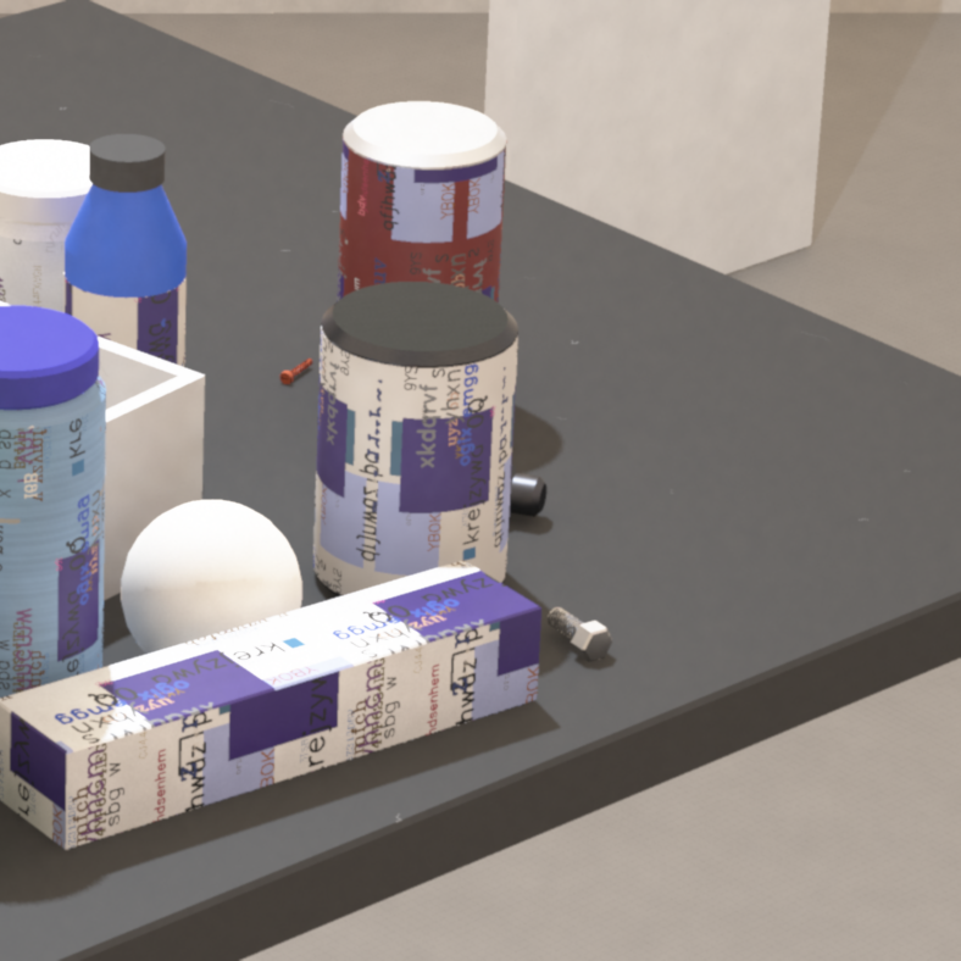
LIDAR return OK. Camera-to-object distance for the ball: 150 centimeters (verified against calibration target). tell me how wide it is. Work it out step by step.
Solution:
Distance from the camera: about 150.0 cm, as given
Endpoints: (121, 592), (287, 543)
Size in pixels = sqrt((287 - 121)^2 + (592 - 543)^2) = 173 px
Focal length: about 5050 px
True size = distance from the camera * size in pixels / focal length = 150.0 * 173 / 5050 = 5.1 cm
